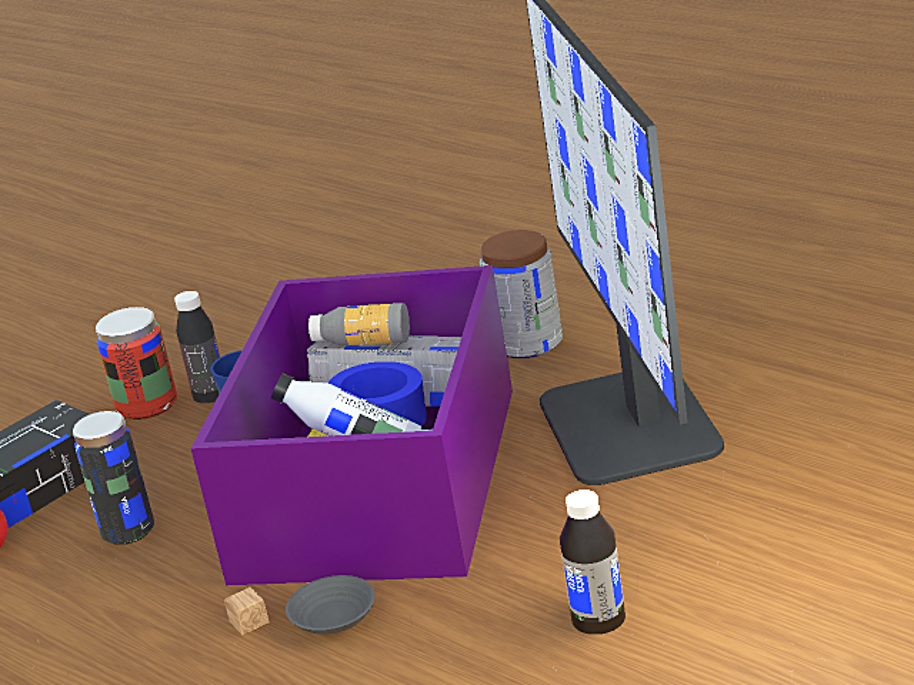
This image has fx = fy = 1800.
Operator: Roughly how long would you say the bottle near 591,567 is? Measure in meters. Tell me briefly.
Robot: I'd put the bottle near 591,567 at 0.14 m.
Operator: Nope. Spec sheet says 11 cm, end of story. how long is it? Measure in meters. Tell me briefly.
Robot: I'll go with the given 0.11 m.
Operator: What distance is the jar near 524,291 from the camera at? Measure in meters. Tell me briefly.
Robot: The camera is 1.67 m from the jar near 524,291.
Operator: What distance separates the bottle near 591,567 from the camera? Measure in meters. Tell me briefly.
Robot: Depth: 1.29 m.
